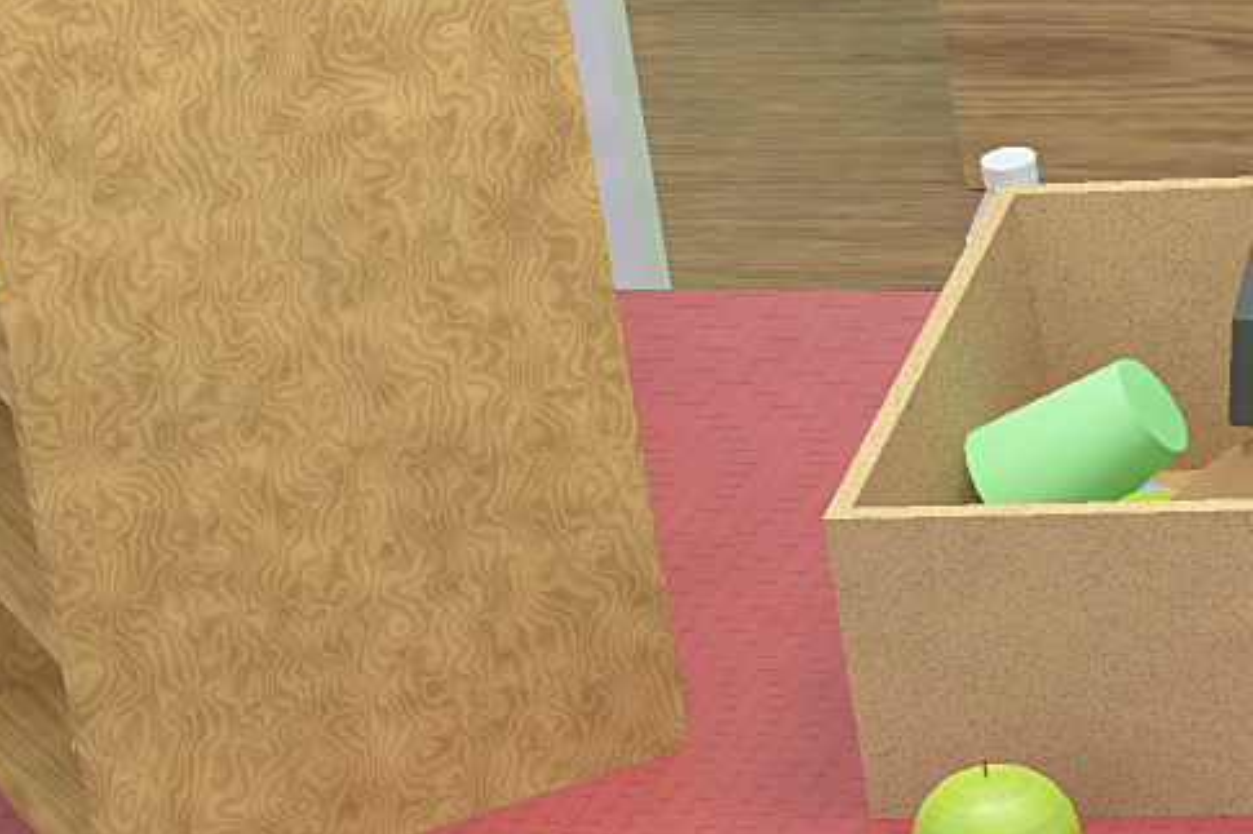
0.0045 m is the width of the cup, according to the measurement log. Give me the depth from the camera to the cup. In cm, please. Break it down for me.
0.0045 m can't be right, so I'll go by the picture.
Physical size ≈ 6.2 cm
Edges: (1052, 396), (1103, 503)
Size in the image = √((1103 − 1052)² + (503 − 396)²) = 119 px
Focal length ≈ 9620 px
Depth = focal length × physical size ÷ size in the image = 9620 × 6.2 ÷ 119 = 501.2 cm
